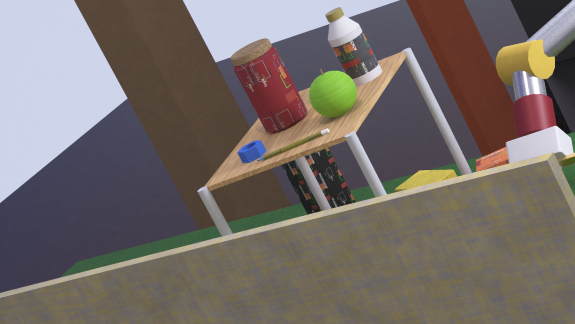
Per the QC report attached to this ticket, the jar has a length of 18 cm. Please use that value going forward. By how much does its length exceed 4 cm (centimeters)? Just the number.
14
